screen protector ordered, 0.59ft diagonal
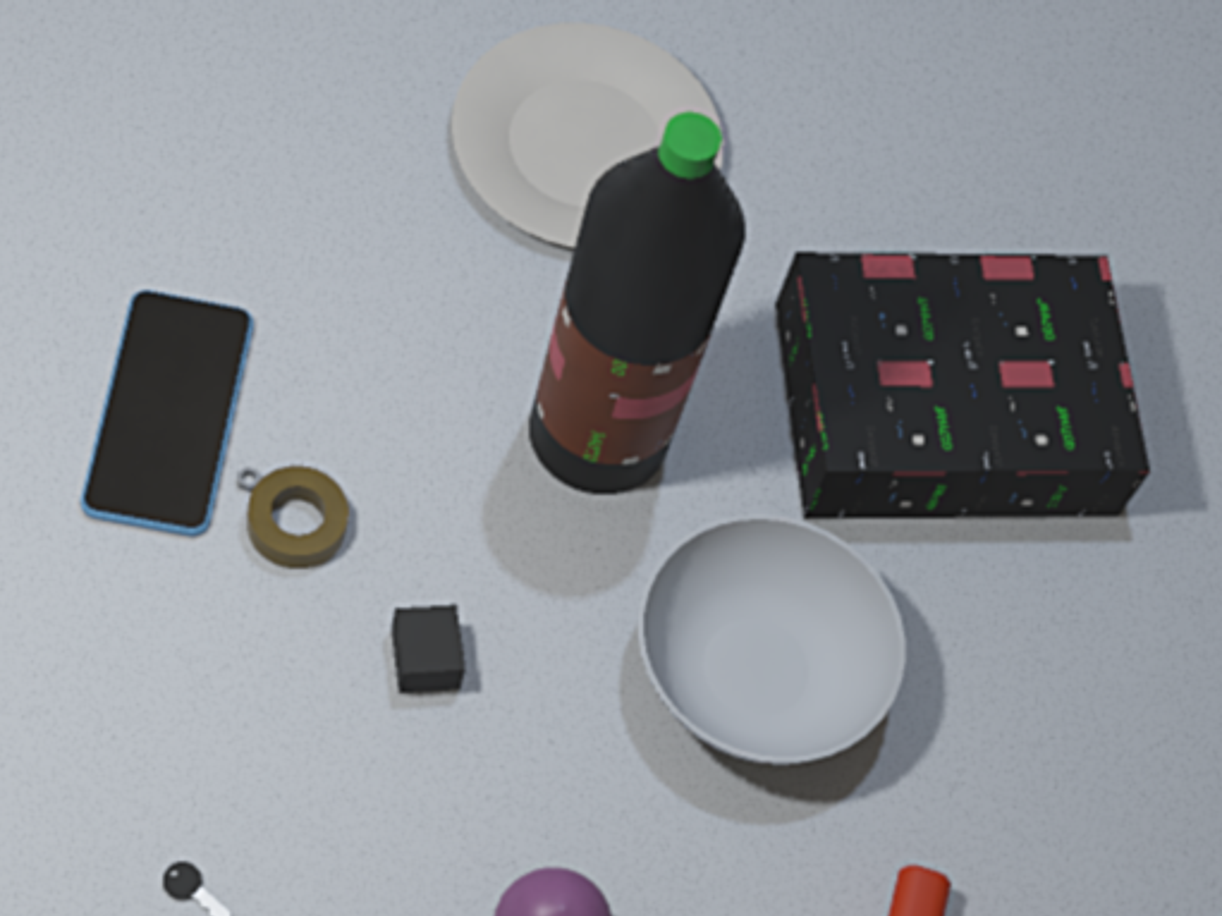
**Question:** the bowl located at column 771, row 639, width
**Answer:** roughly 0.5ft

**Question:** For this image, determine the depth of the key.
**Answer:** roughly 4.8ft

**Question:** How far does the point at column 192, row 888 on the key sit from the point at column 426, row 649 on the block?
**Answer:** roughly 0.6ft

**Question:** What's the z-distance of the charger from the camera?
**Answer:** roughly 4.9ft

